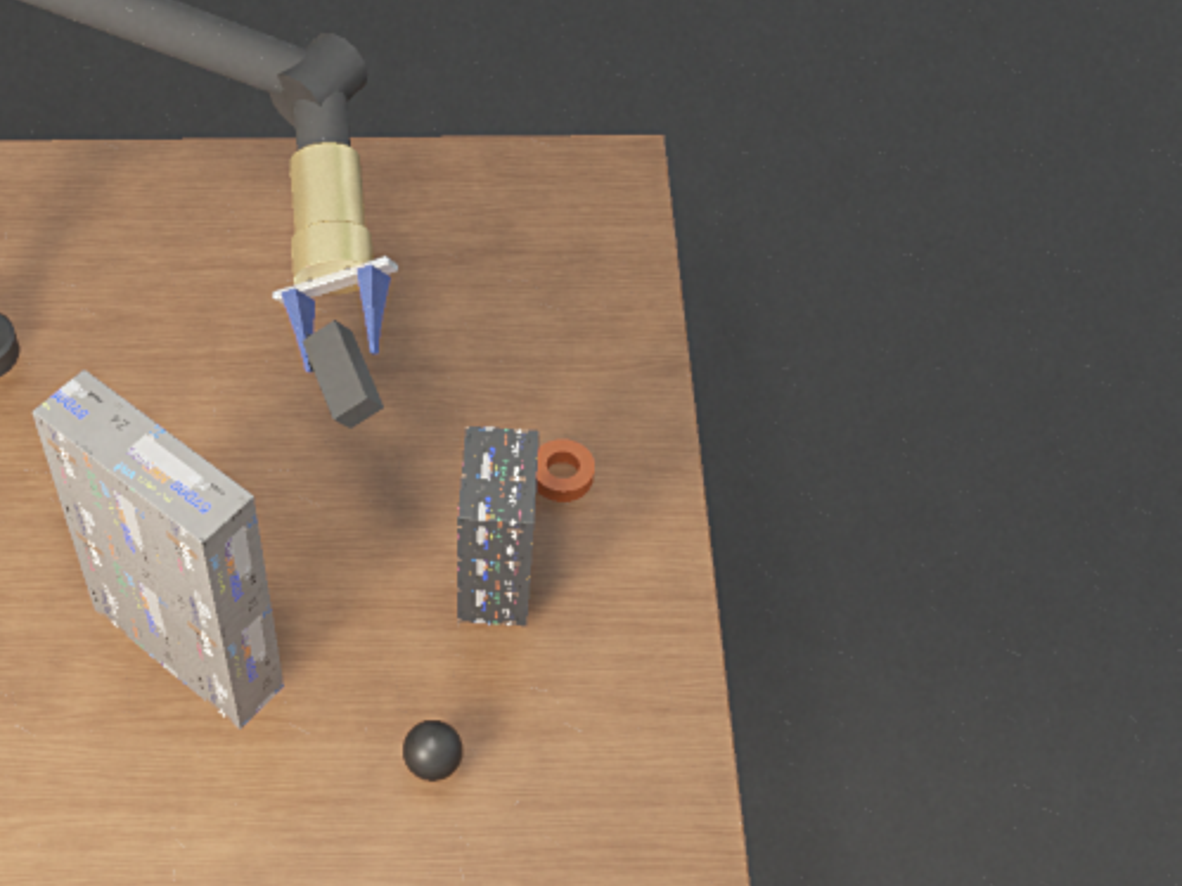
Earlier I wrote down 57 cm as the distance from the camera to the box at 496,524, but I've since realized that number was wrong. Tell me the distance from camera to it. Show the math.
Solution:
Physical size ≈ 6.1 cm
Edge pixels: (457, 523), (530, 528)
Apparent size = √((530 - 457)² + (528 - 523)²) = 73 px
Focal length ≈ 1770 px
Distance from the camera = focal length × physical size / apparent size = 1770 × 6.1 / 73 = 147.9 cm
